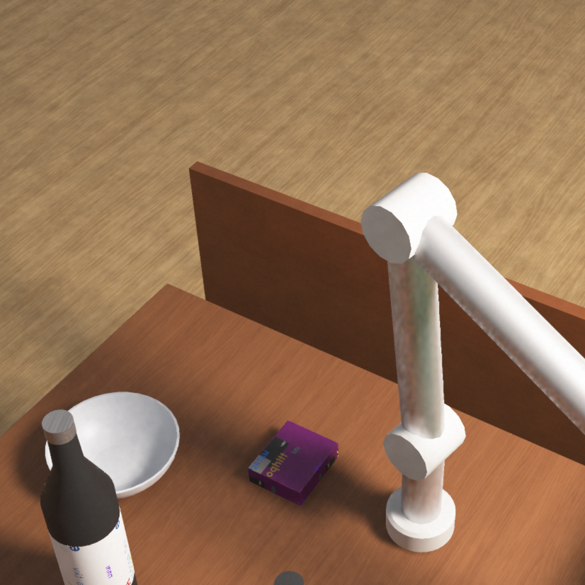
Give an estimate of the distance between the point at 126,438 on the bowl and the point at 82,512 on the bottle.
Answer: 0.324 meters.
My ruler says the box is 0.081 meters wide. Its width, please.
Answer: 0.081 meters.
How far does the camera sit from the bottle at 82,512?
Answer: 1.15 meters.
